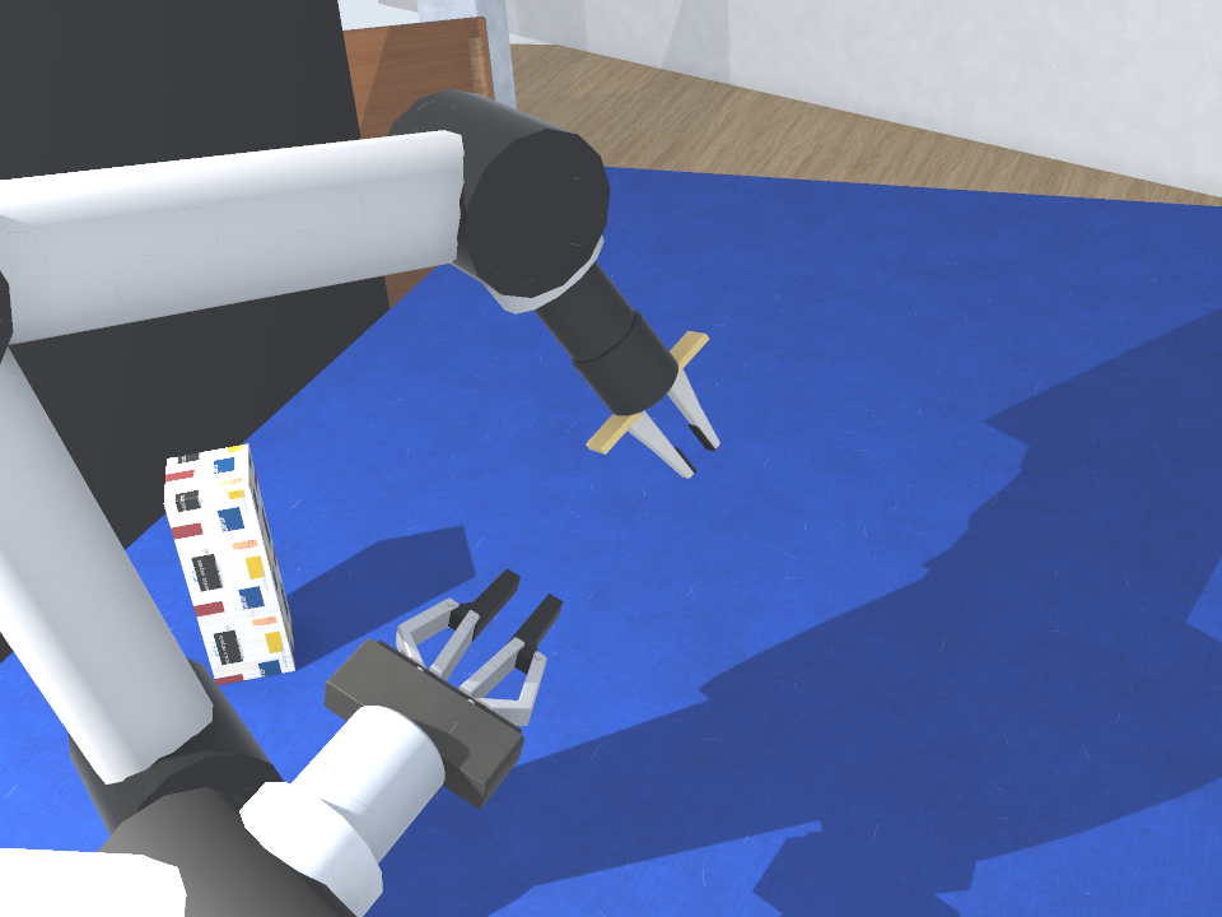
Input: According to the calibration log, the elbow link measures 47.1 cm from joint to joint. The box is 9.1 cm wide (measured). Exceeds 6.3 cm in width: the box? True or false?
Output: true
